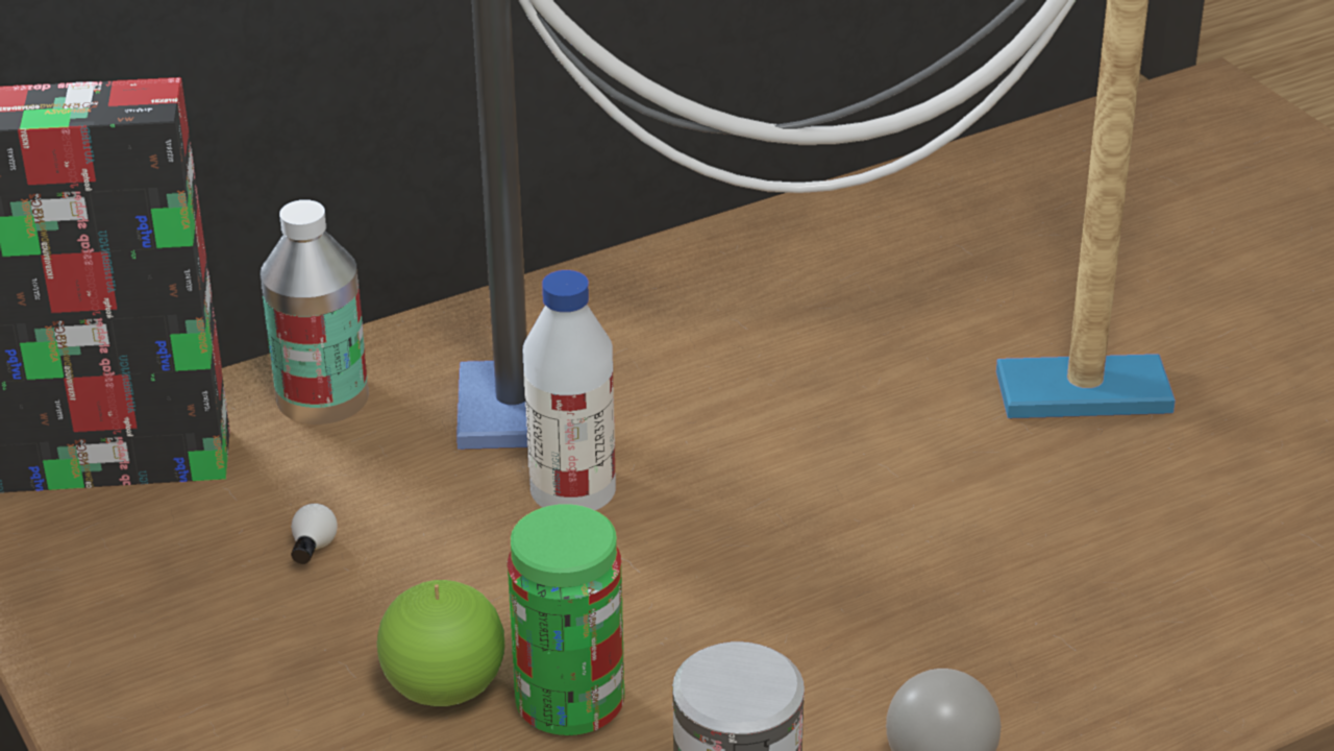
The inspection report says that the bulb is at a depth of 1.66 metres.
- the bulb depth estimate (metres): 1.66
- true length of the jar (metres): 0.14
